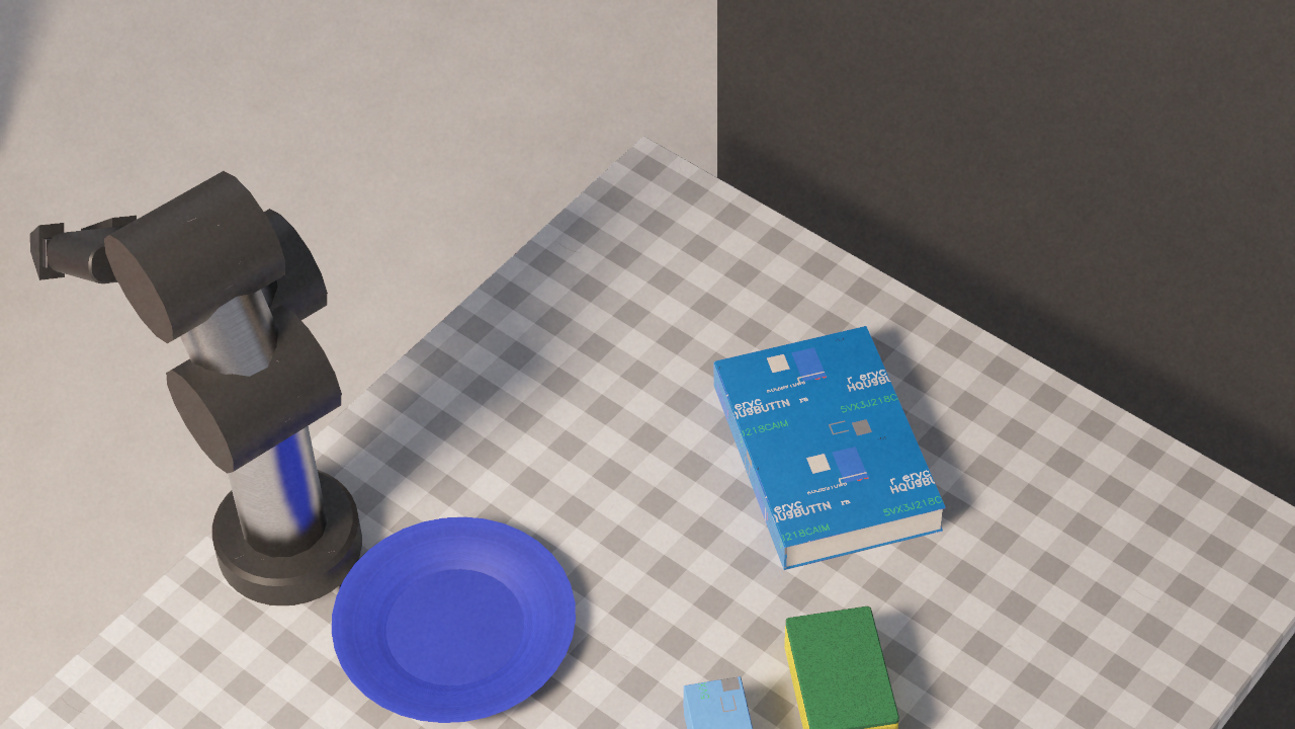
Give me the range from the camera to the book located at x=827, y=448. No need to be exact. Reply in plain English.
The distance between the lens and the book located at x=827, y=448 is 2 meters.
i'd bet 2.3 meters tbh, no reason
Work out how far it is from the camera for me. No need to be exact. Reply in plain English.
The range from the camera to the book located at x=827, y=448 is 2 meters.
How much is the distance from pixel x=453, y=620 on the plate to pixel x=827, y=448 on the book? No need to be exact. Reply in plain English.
The straight-line distance between pixel x=453, y=620 on the plate and pixel x=827, y=448 on the book is 0.3 meters.
